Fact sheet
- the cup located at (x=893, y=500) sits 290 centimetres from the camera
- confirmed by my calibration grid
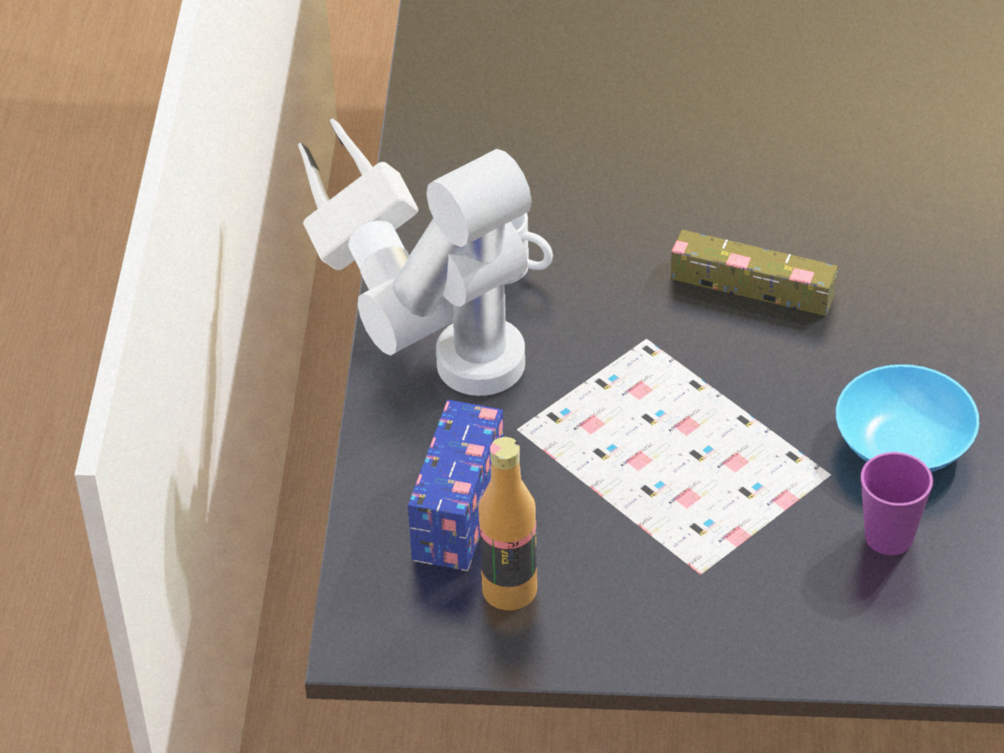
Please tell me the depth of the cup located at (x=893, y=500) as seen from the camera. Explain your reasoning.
Depth ≈ 290.0 cm, as given
Answer: 290.0 cm
